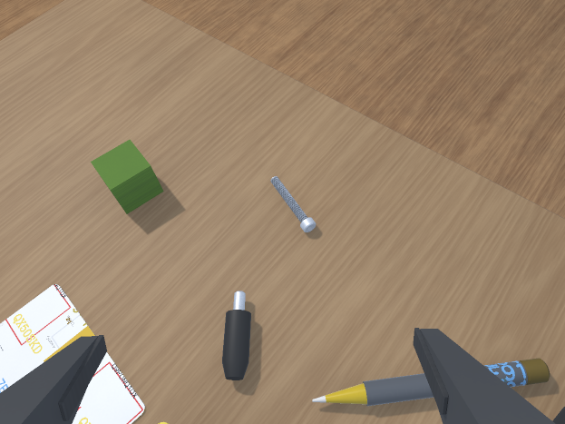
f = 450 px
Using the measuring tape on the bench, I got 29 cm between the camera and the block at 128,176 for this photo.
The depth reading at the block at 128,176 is 29 cm.
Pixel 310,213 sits 30.1 cm from the camera.
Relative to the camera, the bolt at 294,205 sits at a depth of 29.7 cm.
